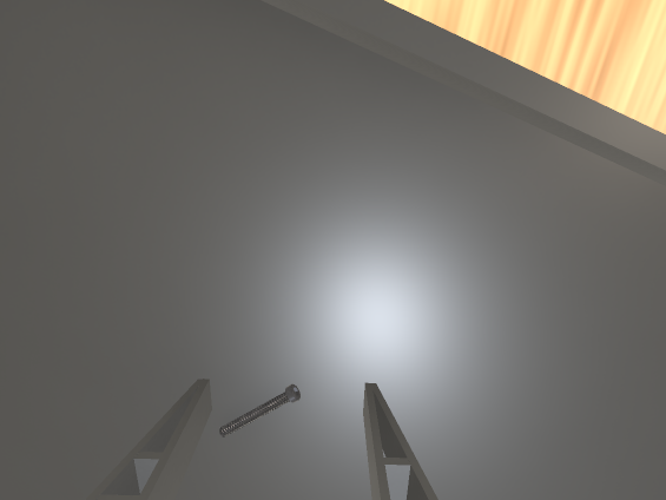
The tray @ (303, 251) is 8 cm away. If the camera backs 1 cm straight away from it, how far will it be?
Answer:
9 cm
